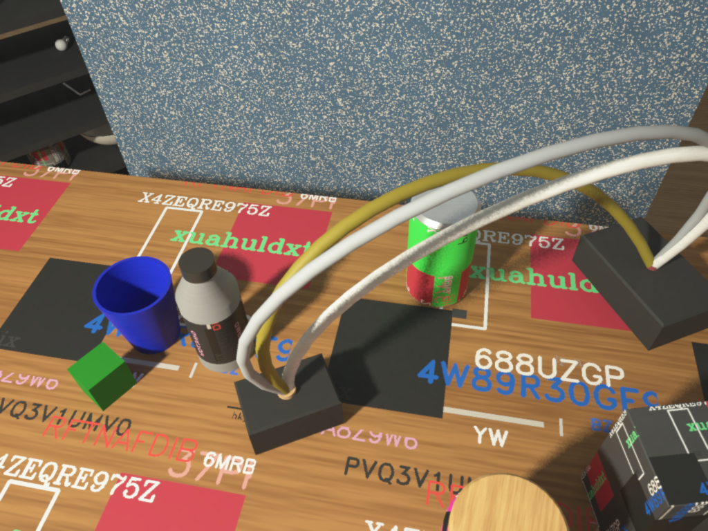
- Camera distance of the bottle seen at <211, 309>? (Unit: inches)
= 20.1
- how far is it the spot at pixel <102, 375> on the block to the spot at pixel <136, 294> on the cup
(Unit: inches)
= 3.8
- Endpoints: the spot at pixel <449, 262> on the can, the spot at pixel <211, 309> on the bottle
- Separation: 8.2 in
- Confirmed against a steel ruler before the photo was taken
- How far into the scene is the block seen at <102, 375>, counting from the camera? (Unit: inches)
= 19.5
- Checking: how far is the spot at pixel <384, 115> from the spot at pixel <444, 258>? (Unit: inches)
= 16.8
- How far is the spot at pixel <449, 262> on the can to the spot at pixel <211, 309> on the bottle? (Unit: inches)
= 8.2
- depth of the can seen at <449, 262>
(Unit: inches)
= 20.7
